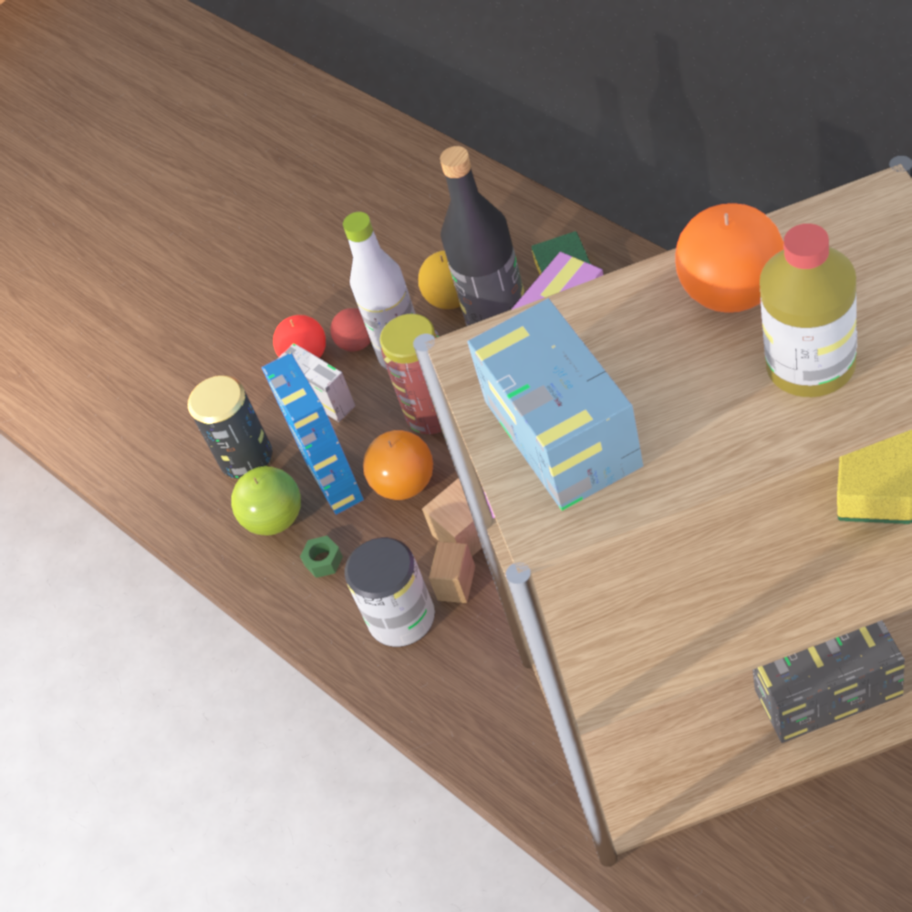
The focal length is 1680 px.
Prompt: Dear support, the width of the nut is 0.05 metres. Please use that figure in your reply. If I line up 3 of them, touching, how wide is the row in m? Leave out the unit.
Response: 0.15

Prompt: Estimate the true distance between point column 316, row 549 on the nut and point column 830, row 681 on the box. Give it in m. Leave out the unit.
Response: 0.63

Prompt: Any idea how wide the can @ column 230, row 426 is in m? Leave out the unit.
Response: 0.07

